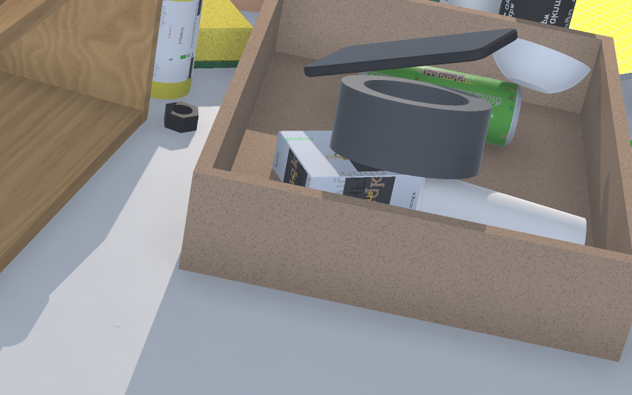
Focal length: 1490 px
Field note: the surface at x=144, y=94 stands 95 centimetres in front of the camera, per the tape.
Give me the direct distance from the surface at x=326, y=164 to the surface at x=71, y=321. ~20.7 centimetres.
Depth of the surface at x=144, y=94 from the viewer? 95 centimetres.
